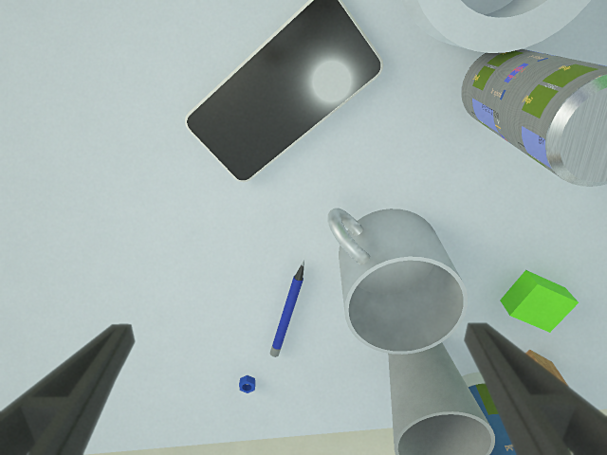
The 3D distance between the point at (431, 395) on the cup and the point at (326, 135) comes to 22 centimeters.
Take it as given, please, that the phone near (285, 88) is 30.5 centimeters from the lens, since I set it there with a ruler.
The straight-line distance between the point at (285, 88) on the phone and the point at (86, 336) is 31.7 centimeters.
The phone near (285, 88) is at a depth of 30.5 centimeters.
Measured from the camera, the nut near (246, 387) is 45.1 centimeters away.
